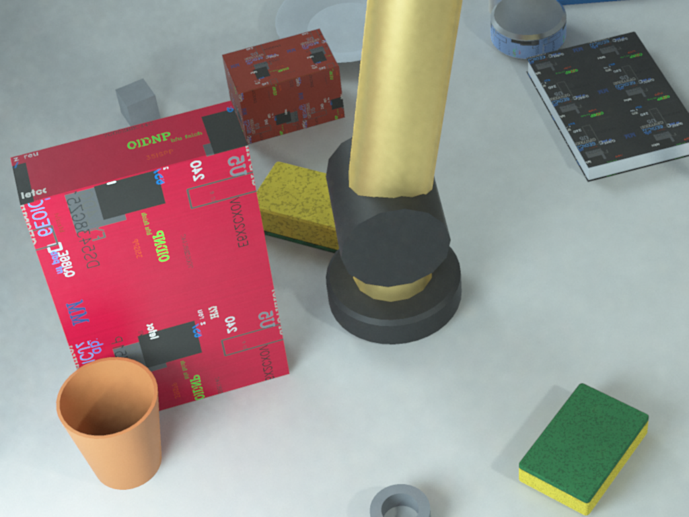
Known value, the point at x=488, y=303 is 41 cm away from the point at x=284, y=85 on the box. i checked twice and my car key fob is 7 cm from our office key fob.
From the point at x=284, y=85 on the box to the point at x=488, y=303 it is 41 cm.
